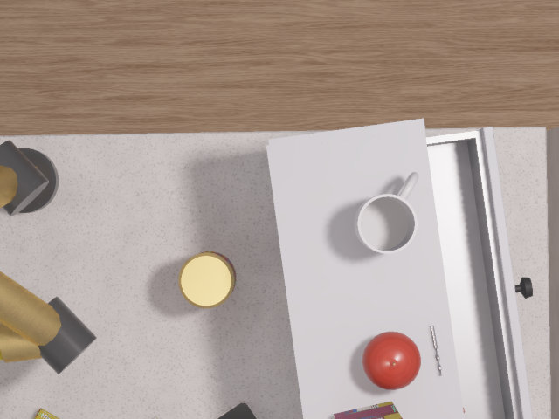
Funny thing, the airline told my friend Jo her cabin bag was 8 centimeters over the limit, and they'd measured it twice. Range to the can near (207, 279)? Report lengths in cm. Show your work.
Actual span: about 7.6 cm
Edges: (178, 279), (236, 279)
Apparent span = 236 - 178 = 58 px
Focal length: about 1510 px
Distance = focal length * actual span / apparent span = 1510 * 7.6 / 58 = 197.9 cm
